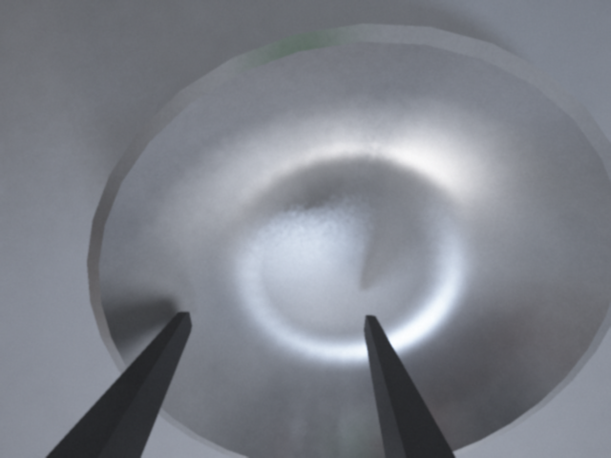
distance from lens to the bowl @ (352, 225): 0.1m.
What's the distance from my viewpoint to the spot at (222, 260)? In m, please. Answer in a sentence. It's 0.102m away.
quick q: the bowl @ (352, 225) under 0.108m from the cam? yes
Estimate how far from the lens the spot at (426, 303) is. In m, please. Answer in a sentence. That's 0.113m.
